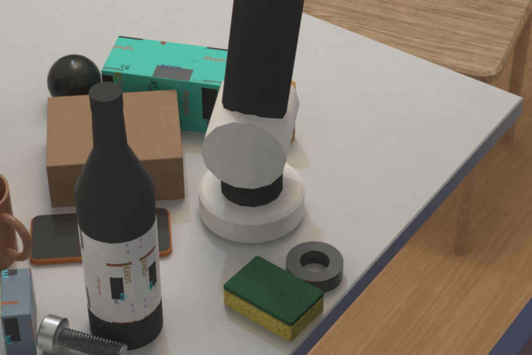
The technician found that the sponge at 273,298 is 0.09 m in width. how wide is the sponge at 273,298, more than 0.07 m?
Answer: yes
